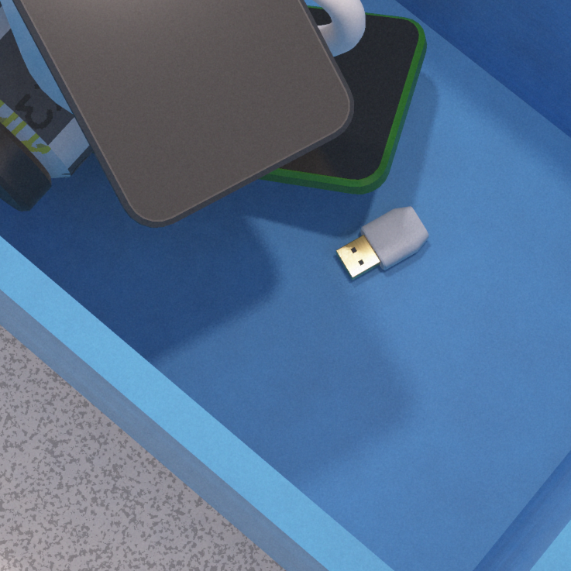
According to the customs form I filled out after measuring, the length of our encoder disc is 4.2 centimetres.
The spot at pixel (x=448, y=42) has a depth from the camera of 62.1 centimetres.
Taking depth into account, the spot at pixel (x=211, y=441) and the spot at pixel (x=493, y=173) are 26.8 centimetres apart.
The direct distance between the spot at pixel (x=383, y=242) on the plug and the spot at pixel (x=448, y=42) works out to 8.6 centimetres.
